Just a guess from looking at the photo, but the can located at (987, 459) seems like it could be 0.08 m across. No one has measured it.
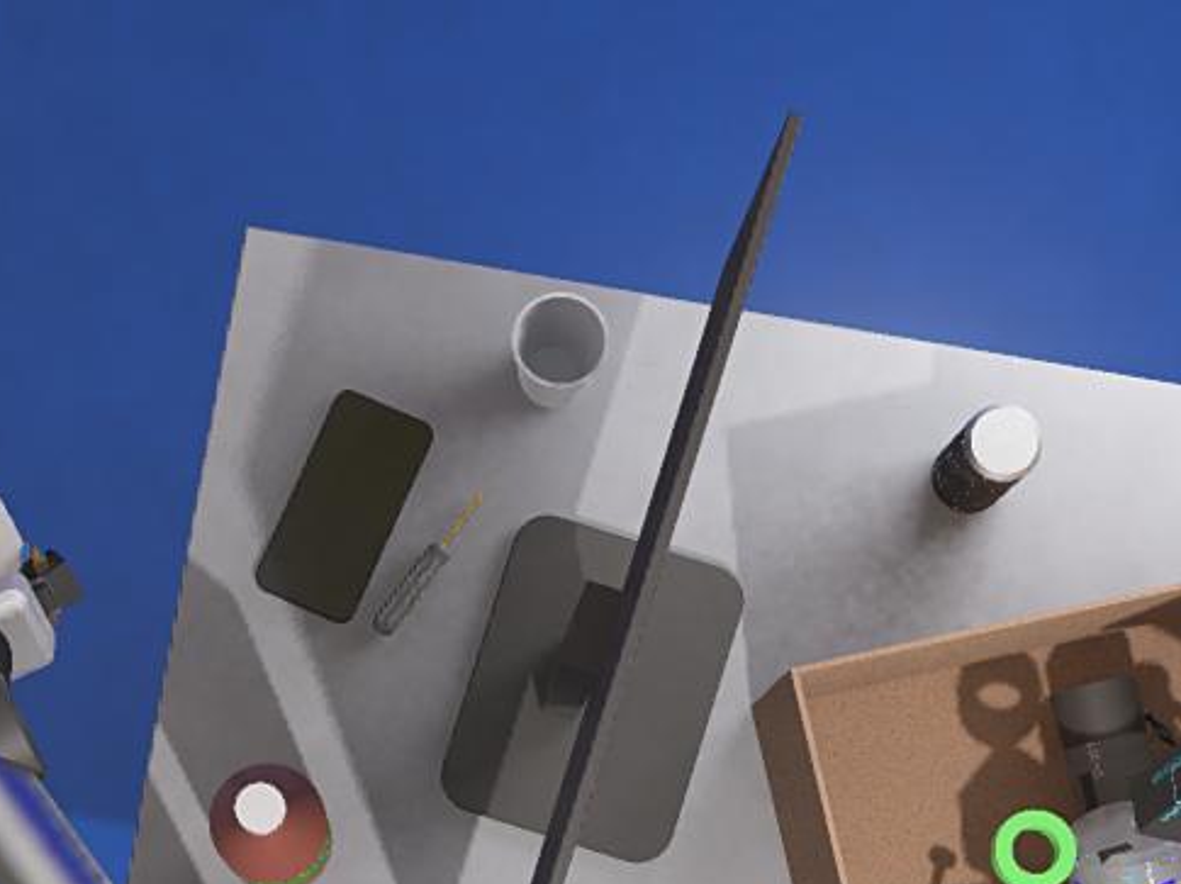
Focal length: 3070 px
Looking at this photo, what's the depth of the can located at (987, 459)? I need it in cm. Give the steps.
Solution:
True size ≈ 4.9 cm
Edges: (960, 433), (1012, 485)
Size in pixels = √((1012 − 960)² + (485 − 433)²) = 74 px
Depth = focal length × true size / size in pixels = 3070 × 4.9 / 74 = 203.3 cm
